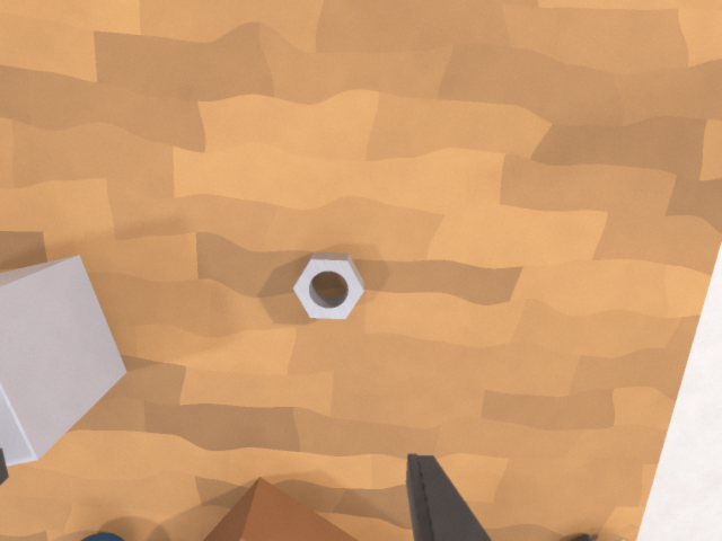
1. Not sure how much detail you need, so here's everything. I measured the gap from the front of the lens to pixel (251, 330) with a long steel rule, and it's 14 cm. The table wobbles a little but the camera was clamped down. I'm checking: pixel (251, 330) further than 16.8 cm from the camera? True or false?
False
